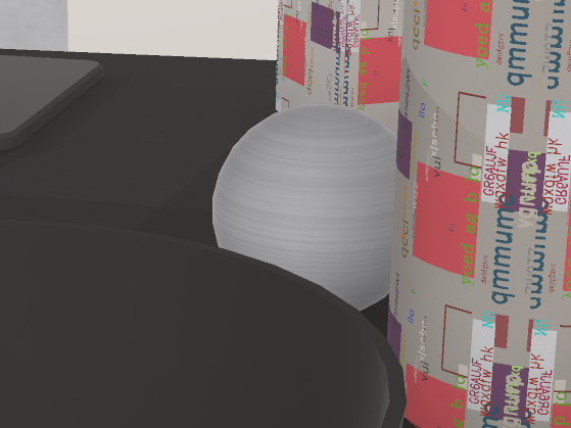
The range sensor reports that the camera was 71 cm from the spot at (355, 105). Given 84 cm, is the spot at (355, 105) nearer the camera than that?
Yes
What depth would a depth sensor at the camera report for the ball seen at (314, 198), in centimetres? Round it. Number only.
47
